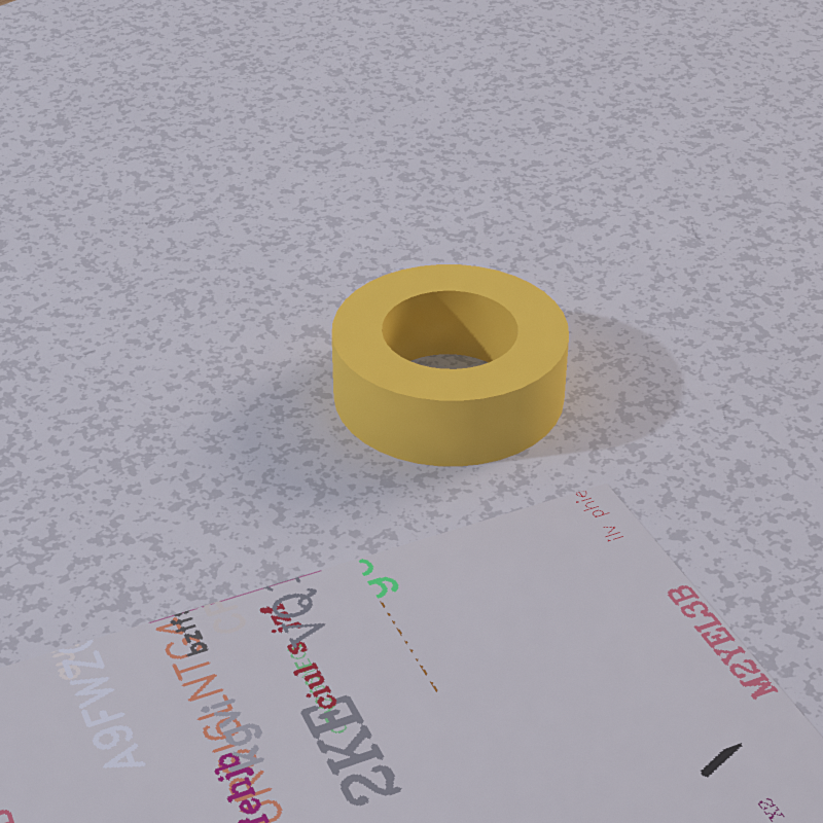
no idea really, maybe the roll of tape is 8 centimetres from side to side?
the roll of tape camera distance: 37 centimetres
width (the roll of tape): 5 centimetres
